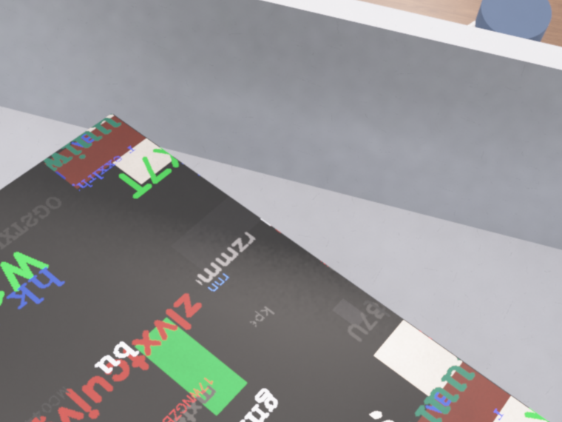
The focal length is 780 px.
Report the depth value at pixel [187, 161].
46.1 cm

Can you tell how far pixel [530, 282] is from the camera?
42.8 cm

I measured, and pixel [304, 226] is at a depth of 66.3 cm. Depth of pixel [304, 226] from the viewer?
66.3 cm

